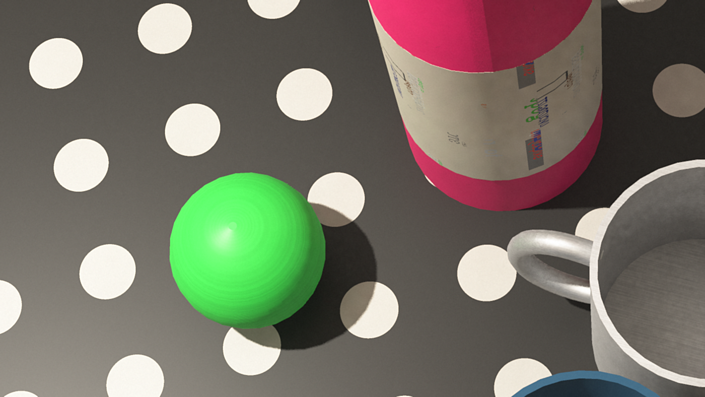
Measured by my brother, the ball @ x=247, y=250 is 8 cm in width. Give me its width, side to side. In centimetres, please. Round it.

8

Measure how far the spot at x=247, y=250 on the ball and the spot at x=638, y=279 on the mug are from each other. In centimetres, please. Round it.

21

